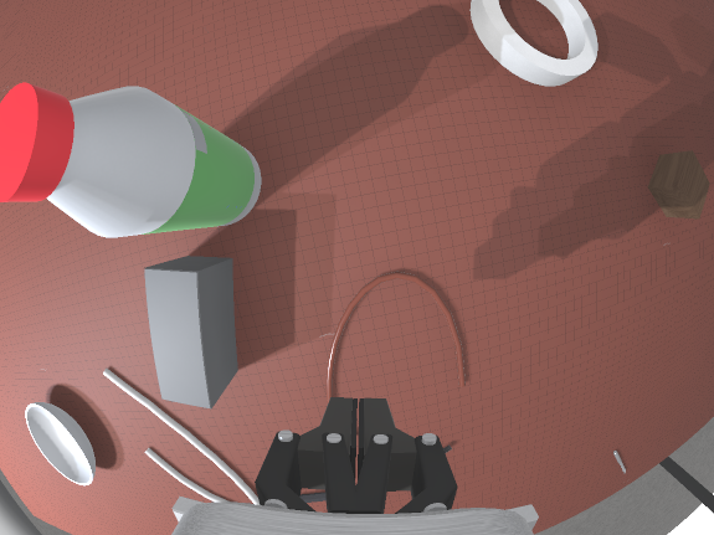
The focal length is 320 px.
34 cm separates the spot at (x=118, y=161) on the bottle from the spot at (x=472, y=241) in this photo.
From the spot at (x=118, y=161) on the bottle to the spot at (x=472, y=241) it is 34 cm.
